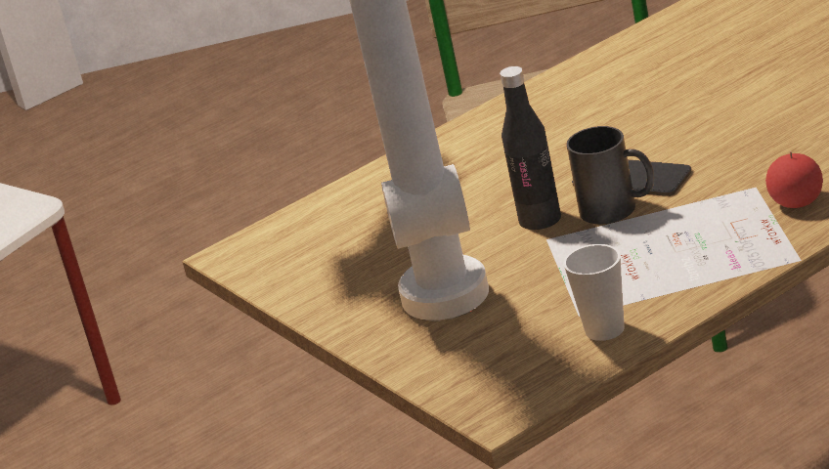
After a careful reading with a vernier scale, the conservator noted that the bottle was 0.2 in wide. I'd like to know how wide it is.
About 0.2 feet, going by the photo. Is 0.2 in a typo?

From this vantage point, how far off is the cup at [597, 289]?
9.3 feet

